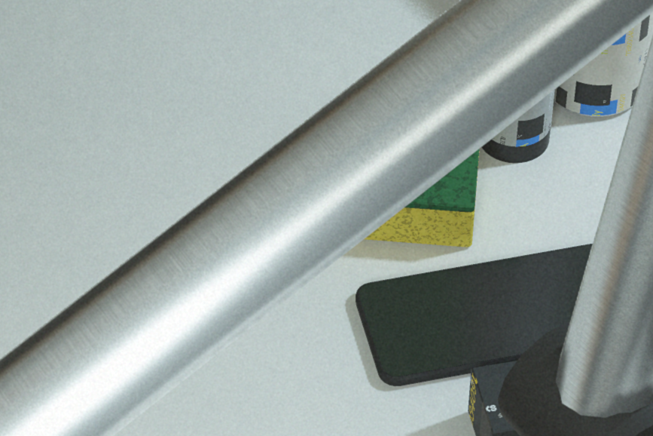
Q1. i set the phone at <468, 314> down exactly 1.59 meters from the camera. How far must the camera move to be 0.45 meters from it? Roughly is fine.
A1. 1.14 meters

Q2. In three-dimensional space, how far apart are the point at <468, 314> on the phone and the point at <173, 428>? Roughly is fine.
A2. approximately 0.19 meters

